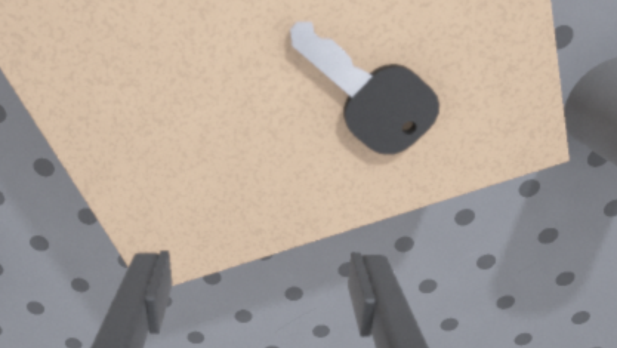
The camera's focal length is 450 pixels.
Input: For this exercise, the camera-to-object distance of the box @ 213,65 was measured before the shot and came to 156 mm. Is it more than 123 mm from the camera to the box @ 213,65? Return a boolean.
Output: True
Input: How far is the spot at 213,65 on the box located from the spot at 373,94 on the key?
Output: 57 mm.
